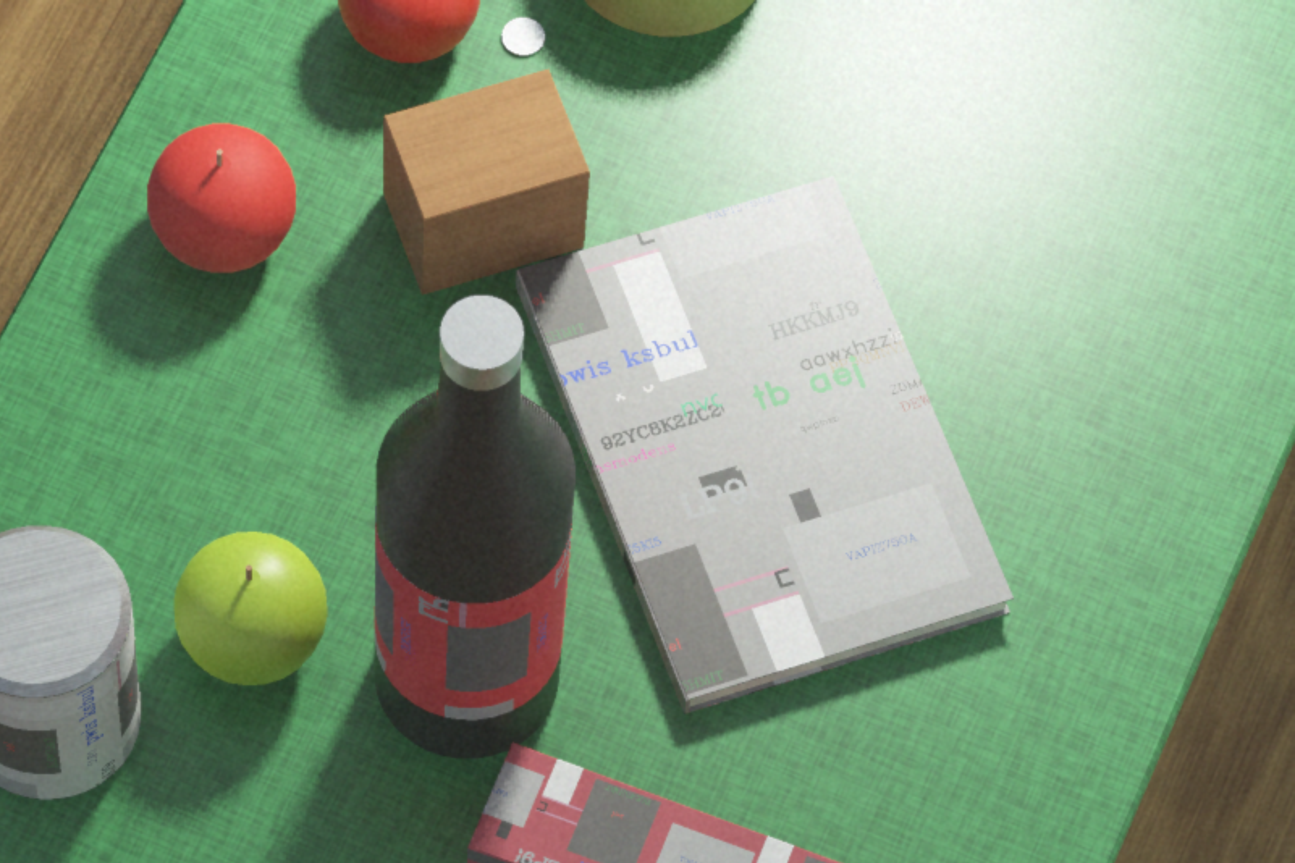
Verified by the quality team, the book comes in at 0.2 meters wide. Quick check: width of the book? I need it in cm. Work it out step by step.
Actual size ≈ 20.0 cm (your figure)
There's nothing to calculate: the width is 20.0 cm.
